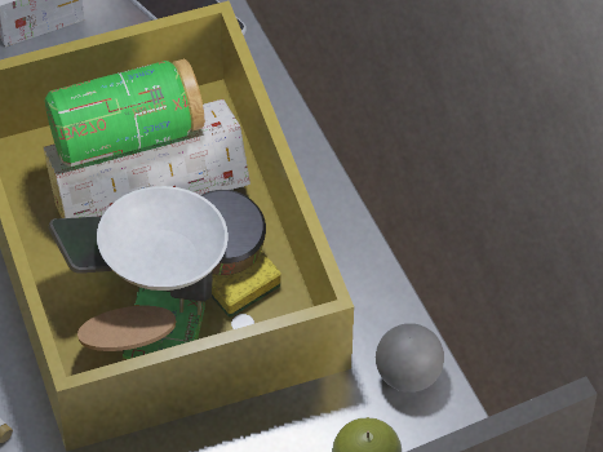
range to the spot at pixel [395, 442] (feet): 7.9
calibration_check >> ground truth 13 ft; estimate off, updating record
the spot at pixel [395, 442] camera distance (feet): 13
